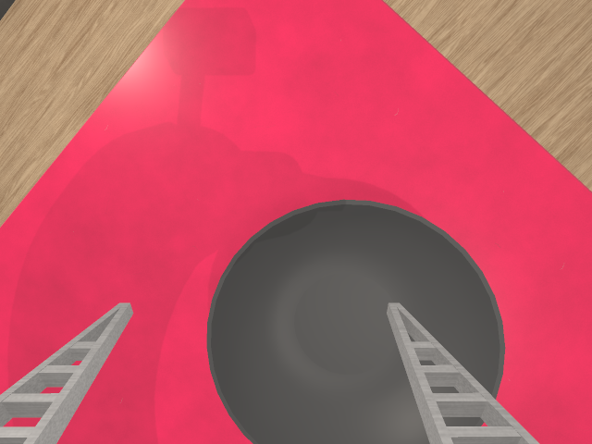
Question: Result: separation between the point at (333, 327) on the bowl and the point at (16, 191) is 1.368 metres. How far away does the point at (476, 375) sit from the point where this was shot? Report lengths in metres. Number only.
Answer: 0.193

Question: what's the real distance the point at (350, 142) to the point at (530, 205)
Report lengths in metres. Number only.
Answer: 0.125

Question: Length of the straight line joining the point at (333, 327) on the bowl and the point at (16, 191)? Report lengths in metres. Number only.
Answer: 1.368

